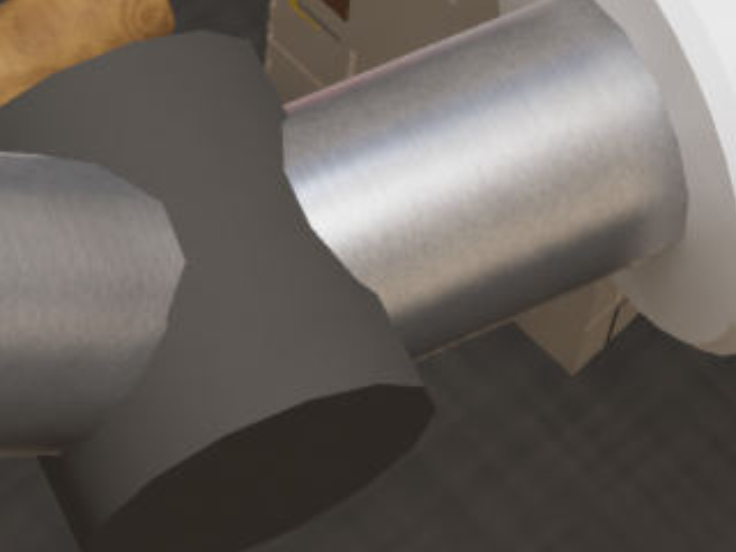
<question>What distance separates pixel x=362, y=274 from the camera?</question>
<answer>Maybe 54.3 centimetres.</answer>
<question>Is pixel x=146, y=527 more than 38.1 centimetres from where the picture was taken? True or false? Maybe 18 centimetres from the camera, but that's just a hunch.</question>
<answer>True.</answer>
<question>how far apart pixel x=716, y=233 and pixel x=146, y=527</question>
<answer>Somewhere around 8.9 centimetres.</answer>
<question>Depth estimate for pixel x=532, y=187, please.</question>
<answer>It's 55.1 centimetres away.</answer>
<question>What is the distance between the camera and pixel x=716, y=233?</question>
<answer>The depth is 55.8 centimetres.</answer>
